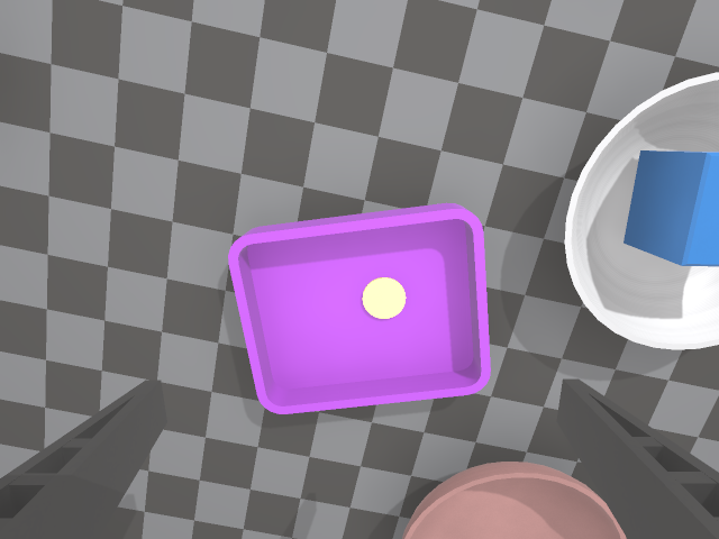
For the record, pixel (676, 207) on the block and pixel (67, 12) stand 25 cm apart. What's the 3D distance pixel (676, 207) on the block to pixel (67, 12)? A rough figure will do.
25 cm.
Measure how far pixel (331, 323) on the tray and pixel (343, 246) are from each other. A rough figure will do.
4 cm.
